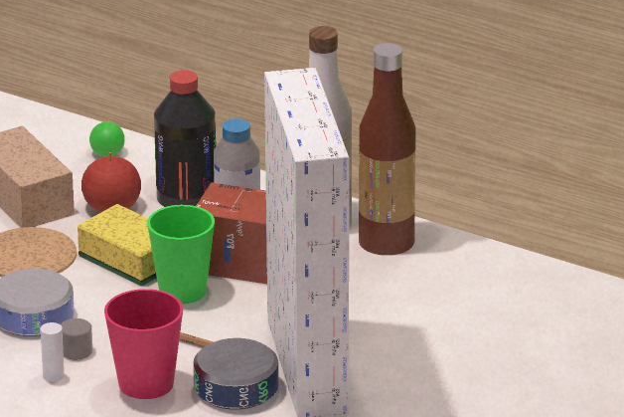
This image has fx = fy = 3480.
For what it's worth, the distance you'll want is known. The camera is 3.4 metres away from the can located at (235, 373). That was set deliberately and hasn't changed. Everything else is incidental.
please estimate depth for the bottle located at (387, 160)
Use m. 3.6 metres
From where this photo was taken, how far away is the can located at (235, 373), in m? 3.4 metres
